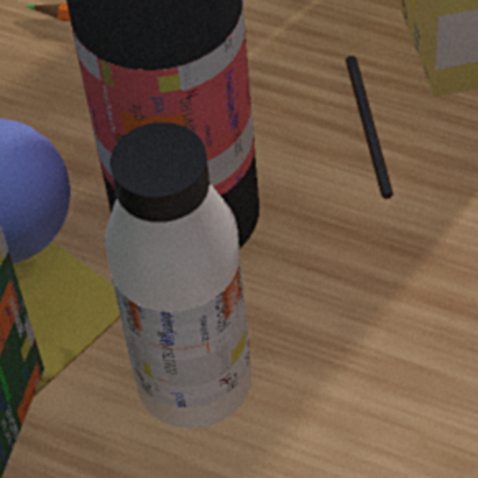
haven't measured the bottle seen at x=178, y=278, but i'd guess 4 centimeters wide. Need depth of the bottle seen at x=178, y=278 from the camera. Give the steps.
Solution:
Actual size ≈ 4.2 cm
Edge pixels: (114, 284), (241, 266)
Size in pixels = √((241 − 114)² + (284 − 266)²) = 128 px
Focal length ≈ 1570 px
Distance = focal length × actual size / size in pixels = 1570 × 4.2 / 128 = 51.5 cm
